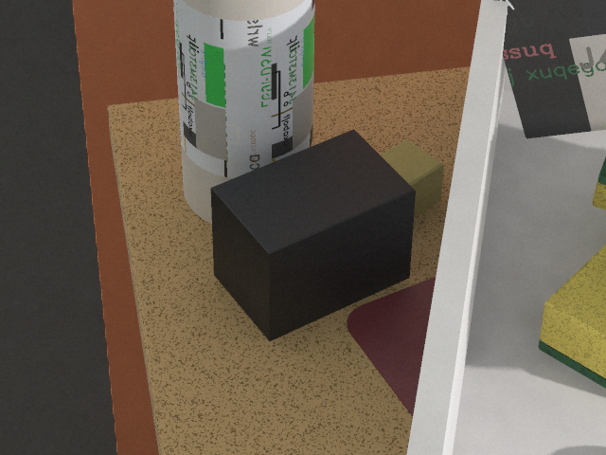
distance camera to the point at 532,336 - 96 cm.
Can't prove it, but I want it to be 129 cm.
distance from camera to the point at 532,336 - 96 cm.
